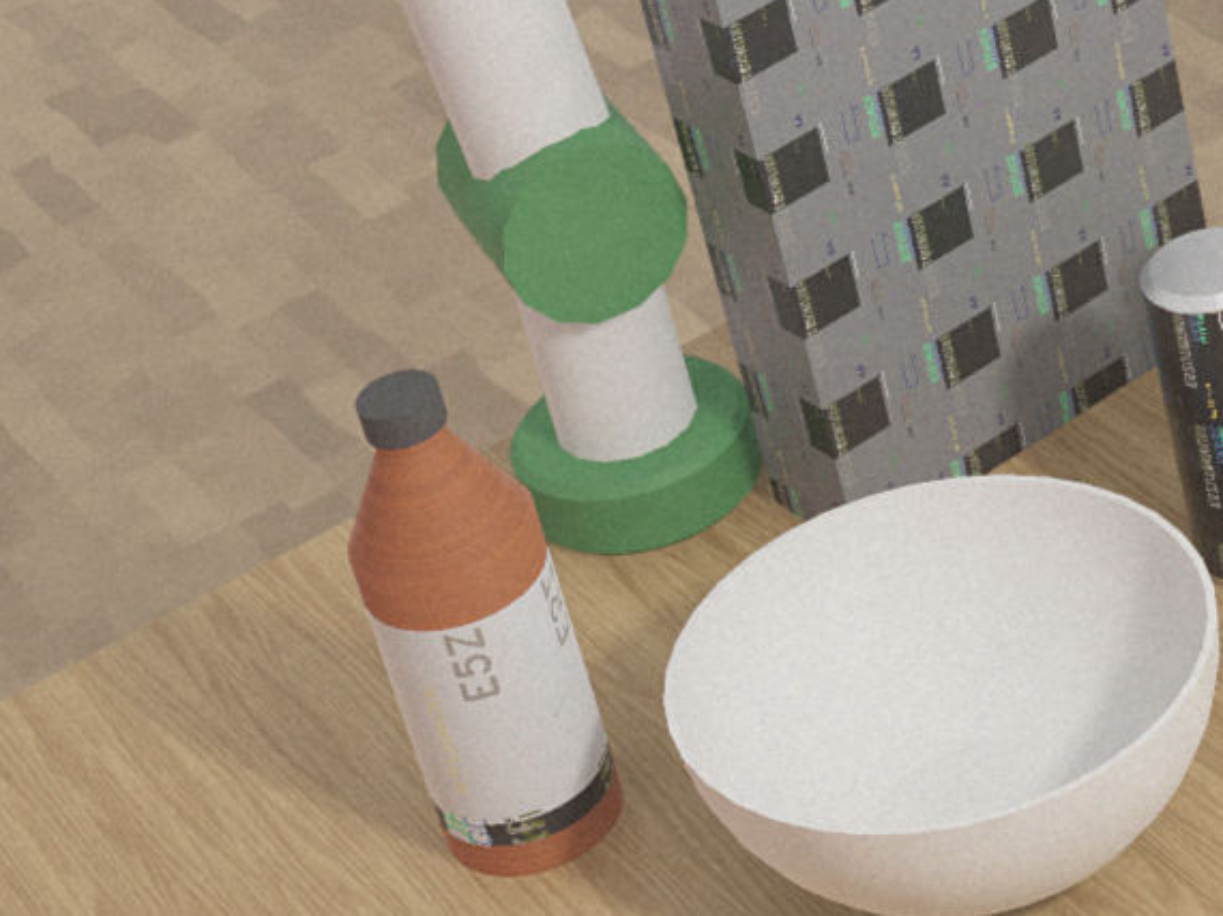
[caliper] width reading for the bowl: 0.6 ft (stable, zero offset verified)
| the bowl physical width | 0.6 ft. |
